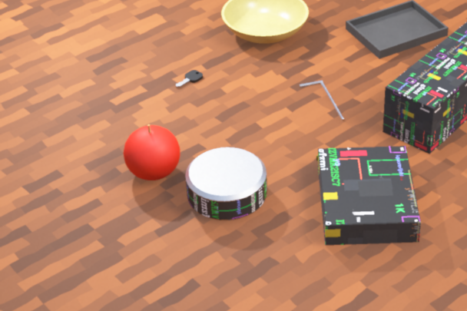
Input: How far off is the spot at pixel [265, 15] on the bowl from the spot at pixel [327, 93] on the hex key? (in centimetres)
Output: 18.8 centimeters
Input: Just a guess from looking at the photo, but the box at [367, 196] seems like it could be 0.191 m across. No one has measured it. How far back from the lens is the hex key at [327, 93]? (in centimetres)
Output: 127.8 centimeters
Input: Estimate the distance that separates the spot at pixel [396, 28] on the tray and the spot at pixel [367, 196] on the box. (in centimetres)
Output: 36 centimeters
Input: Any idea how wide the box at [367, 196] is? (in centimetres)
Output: 9.7 centimeters
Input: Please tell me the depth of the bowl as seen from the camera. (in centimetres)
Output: 141.3 centimeters
